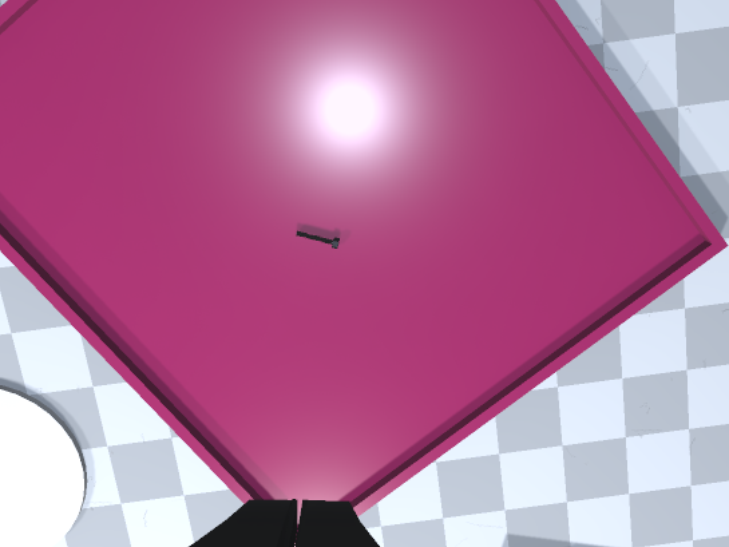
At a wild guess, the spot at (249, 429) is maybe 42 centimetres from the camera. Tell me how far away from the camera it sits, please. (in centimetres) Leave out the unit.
37
